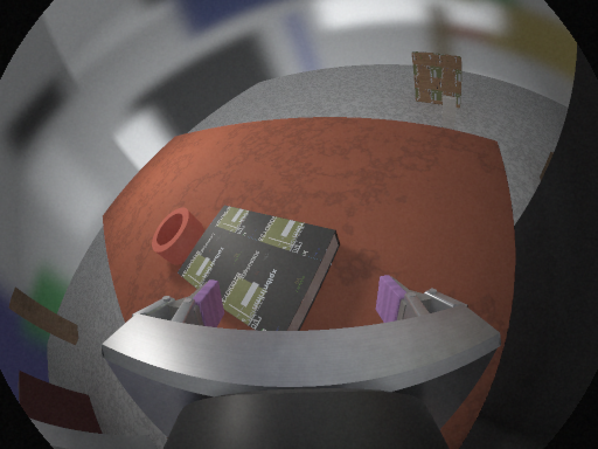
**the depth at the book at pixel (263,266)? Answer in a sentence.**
Seen from the camera, the book at pixel (263,266) lies at a depth of 9.6 inches.

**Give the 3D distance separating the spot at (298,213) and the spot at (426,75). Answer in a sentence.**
In the real scene, the spot at (298,213) and the spot at (426,75) are separated by 88.7 inches, point to point.

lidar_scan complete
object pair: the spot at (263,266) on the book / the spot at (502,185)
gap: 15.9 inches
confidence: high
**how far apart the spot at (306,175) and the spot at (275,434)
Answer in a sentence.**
In the real scene, the spot at (306,175) and the spot at (275,434) are separated by 15 inches, point to point.

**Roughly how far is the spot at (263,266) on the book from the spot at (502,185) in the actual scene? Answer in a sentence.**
A string stretched from the spot at (263,266) on the book to the spot at (502,185) would measure 15.9 inches.

